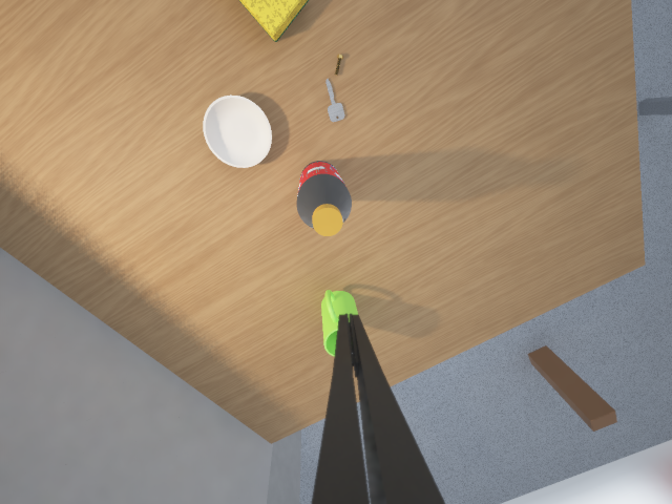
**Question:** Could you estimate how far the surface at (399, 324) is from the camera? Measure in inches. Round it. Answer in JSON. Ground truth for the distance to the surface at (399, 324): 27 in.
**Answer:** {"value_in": 27}

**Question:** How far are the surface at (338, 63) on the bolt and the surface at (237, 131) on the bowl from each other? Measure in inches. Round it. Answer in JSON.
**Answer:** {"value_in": 8}

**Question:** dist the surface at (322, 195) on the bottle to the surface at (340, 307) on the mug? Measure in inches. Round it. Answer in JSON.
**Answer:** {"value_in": 12}

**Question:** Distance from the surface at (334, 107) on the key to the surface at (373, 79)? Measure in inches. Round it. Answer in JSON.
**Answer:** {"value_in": 3}

